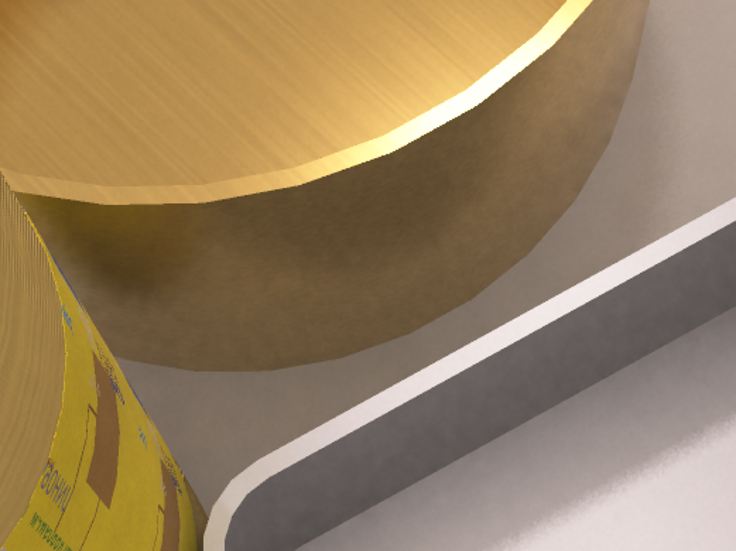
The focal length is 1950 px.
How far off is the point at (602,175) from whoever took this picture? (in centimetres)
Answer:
about 39cm
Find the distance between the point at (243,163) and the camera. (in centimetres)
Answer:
about 40cm
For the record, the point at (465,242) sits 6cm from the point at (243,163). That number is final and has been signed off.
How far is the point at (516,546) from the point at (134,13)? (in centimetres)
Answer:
about 13cm
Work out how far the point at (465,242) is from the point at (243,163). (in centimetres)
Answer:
6cm
